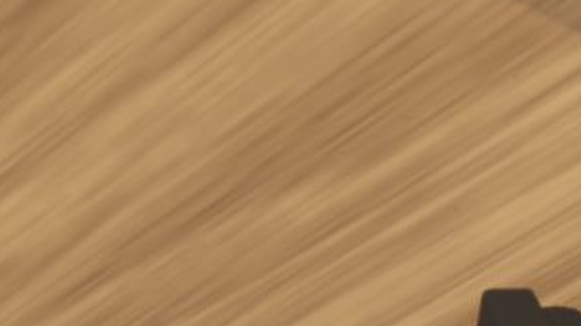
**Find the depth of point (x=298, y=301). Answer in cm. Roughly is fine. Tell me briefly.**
The camera is separated from point (x=298, y=301) by 25 centimeters.

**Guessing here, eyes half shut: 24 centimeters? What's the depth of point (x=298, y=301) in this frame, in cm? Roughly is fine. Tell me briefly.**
Along the camera's viewing axis, point (x=298, y=301) is 25 centimeters out.

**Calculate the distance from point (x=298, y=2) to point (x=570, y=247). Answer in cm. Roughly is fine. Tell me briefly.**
A string stretched from point (x=298, y=2) to point (x=570, y=247) would measure 10 centimeters.

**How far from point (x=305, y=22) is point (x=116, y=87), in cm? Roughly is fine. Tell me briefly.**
From point (x=116, y=87) to point (x=305, y=22) it is 5 centimeters.

